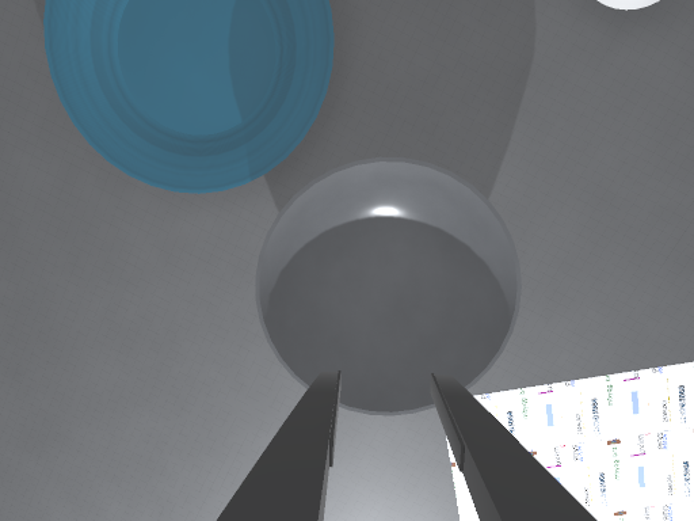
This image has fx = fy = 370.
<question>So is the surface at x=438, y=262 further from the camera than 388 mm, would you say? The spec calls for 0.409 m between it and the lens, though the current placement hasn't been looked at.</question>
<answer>No</answer>
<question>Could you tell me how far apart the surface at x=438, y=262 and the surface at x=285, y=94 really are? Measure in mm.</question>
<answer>186</answer>
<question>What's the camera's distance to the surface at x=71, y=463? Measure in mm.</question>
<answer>367</answer>
